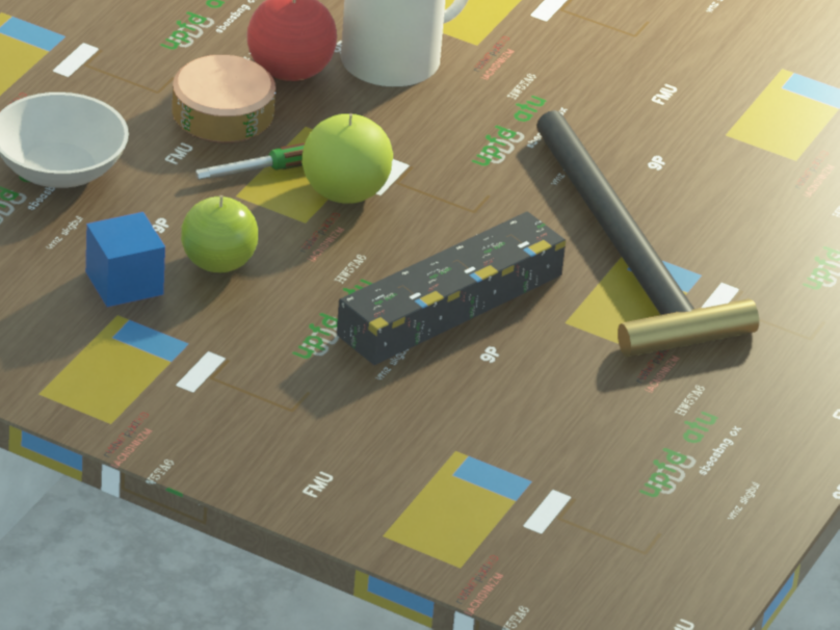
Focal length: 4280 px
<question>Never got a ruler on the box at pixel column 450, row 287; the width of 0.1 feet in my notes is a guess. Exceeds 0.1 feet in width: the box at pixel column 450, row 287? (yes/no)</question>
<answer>yes</answer>
